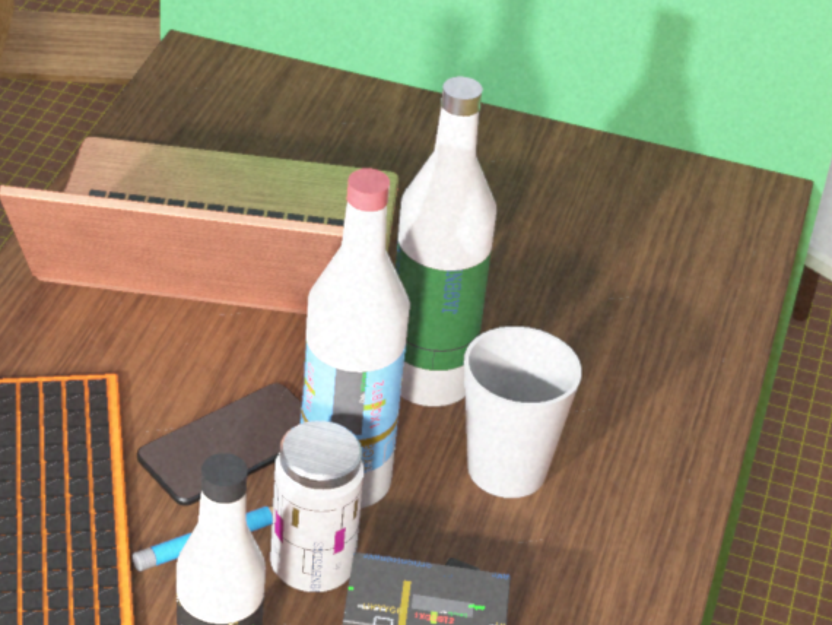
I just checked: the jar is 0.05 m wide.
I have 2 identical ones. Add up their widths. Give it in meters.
0.1
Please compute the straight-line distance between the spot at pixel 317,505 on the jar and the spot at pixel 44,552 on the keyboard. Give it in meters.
0.18
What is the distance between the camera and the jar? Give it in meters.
1.14
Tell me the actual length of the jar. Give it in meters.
0.11
